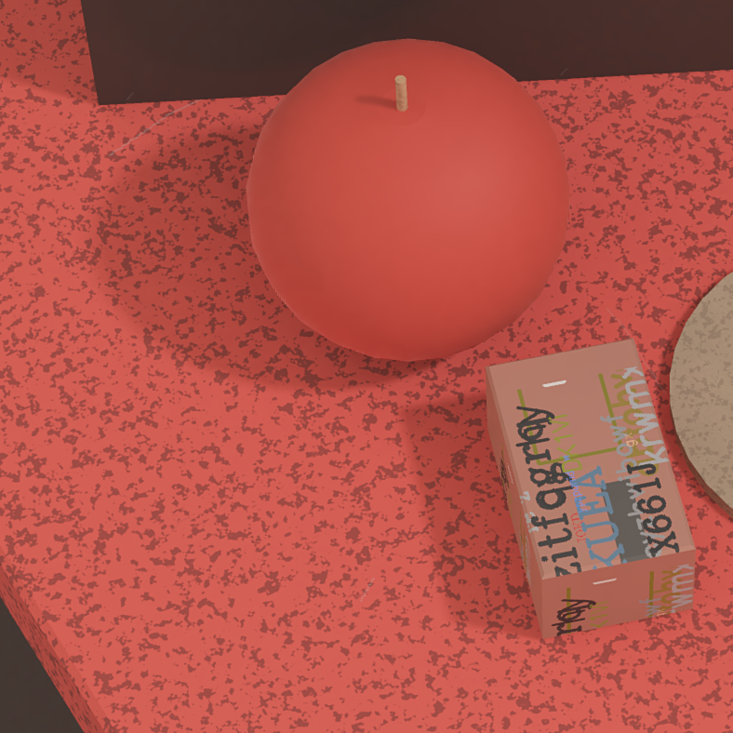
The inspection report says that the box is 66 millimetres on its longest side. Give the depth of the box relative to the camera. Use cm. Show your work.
True size = 6.6 cm (your figure)
Opposite edges: (555, 352), (626, 621)
Size in pixels = √((626 - 555)² + (621 - 352)²) = 278 px
Focal length ≈ 3710 px
Distance = focal length · true size / size in pixels = 3710 · 6.6 / 278 = 88.1 cm
